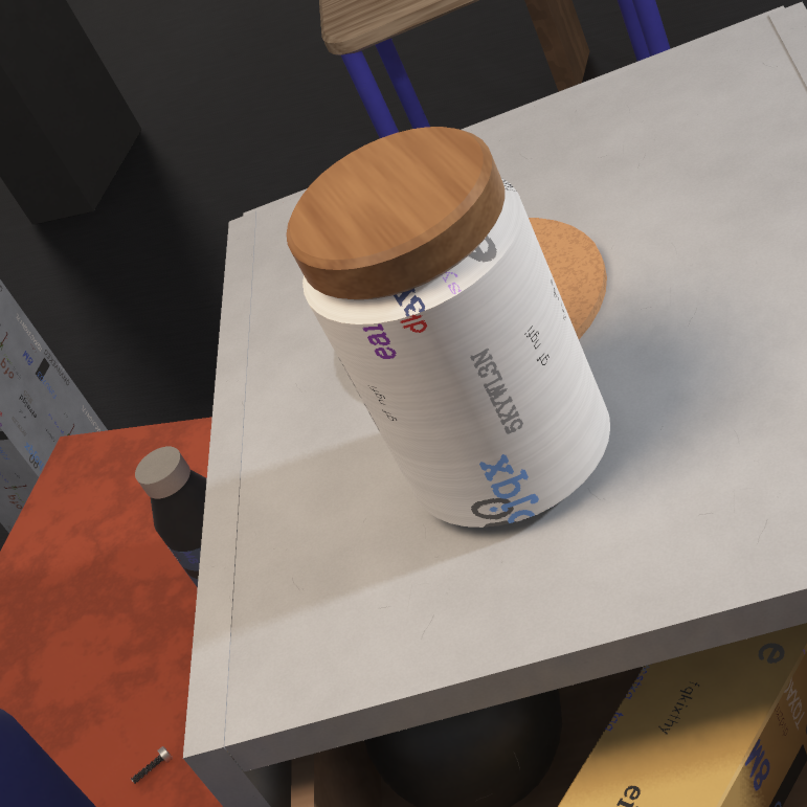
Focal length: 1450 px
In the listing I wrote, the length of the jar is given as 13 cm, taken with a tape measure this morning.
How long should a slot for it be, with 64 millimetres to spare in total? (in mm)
194 millimetres.
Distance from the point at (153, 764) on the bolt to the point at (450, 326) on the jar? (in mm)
540 millimetres.
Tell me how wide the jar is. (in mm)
69 millimetres.
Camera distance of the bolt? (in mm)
888 millimetres.
